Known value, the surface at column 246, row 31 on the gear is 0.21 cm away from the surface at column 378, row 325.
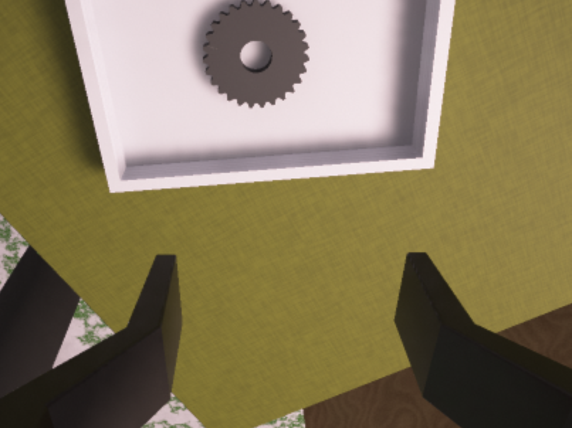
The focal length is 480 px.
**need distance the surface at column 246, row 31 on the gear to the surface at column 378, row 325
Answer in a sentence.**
About 21.9 cm, going by the photo. Is 0.21 cm a typo?

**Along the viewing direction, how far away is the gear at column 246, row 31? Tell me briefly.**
Estimated at 22.3 cm.

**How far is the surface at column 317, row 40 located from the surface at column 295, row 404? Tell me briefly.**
approx 27.3 cm

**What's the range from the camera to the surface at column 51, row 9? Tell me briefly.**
About 21.8 cm.

